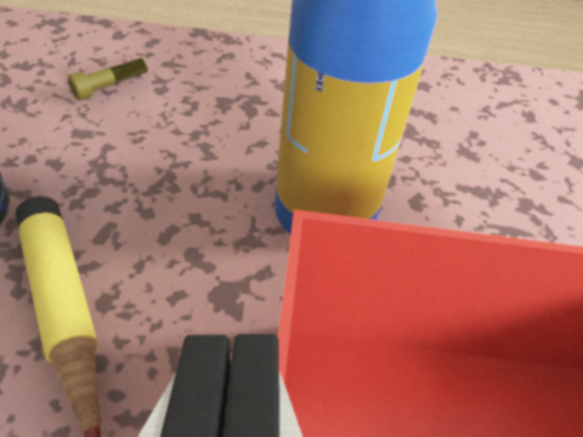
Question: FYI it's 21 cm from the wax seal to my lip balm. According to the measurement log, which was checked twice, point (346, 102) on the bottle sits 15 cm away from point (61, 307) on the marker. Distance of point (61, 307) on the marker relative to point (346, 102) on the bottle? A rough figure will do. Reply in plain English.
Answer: The 3D distance between point (346, 102) on the bottle and point (61, 307) on the marker comes to 15 cm.

